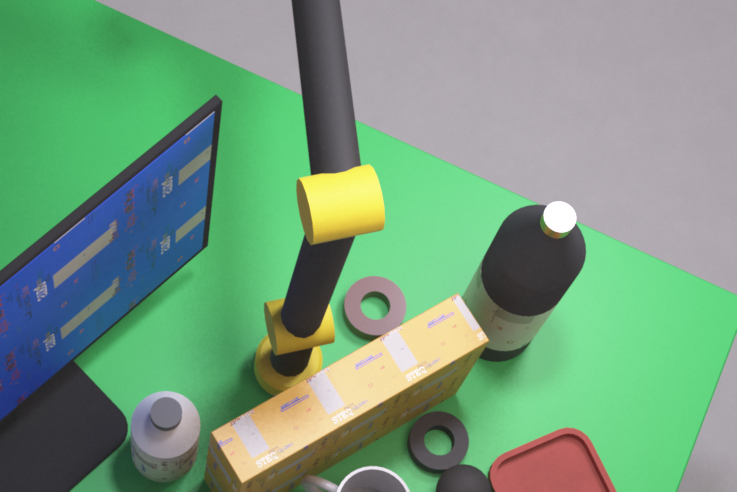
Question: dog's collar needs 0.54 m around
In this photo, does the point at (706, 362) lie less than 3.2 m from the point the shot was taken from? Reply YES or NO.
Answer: YES.

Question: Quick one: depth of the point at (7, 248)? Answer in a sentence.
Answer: Relative to the camera, the point at (7, 248) sits at a depth of 1.79 m.

